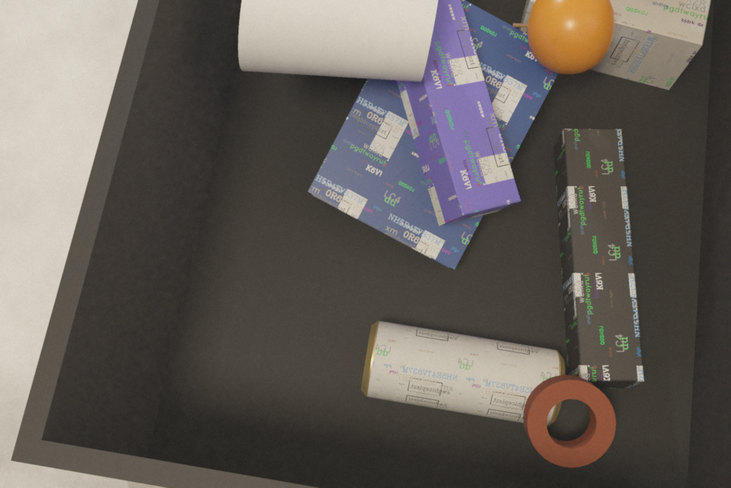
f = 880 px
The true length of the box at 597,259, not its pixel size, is 19.1 centimetres.
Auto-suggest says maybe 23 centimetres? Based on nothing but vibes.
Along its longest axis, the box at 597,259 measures 19.1 centimetres.
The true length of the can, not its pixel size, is 11.4 centimetres.
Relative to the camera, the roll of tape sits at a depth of 56.8 centimetres.
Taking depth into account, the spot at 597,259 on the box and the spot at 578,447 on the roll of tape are 13.8 centimetres apart.
